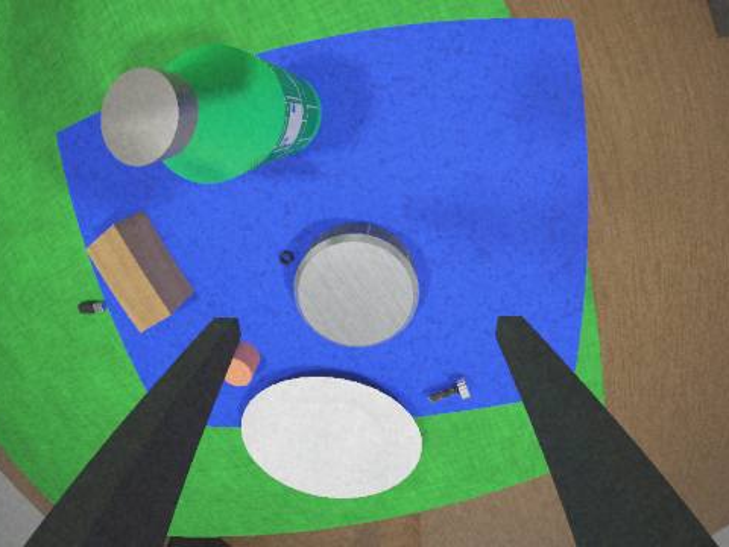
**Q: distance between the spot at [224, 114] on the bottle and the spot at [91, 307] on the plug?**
Just about 293 mm.

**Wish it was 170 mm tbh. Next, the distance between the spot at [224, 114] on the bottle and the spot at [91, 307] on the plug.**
Roughly 293 mm in a straight line.

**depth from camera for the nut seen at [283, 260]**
284 mm, roughly.

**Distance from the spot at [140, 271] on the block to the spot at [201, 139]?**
Just about 178 mm.

